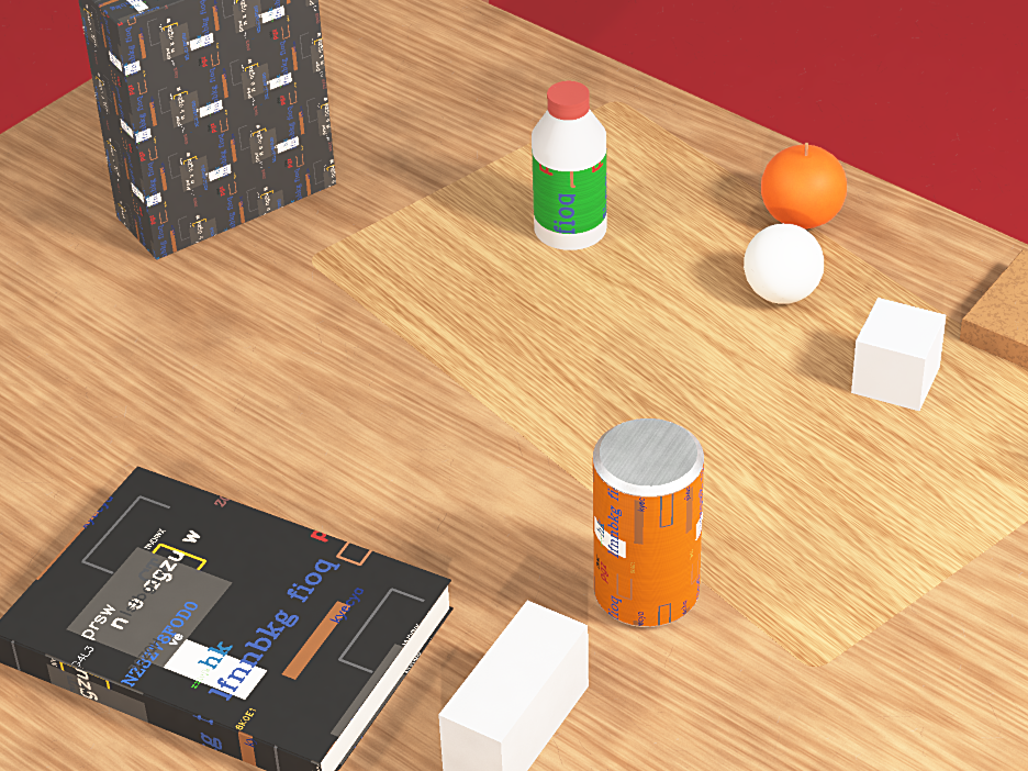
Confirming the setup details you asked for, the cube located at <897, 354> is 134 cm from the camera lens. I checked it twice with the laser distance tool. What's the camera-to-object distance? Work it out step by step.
Depth = 134.0 cm (your figure)
So the depth is 134.0 cm.
